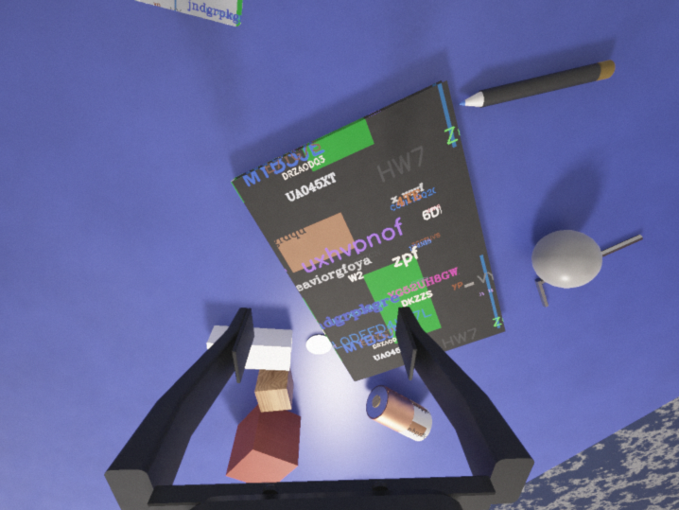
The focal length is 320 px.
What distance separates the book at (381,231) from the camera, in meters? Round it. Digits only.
0.23

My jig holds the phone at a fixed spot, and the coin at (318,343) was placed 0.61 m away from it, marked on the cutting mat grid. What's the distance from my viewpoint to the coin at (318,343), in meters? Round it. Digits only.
0.61

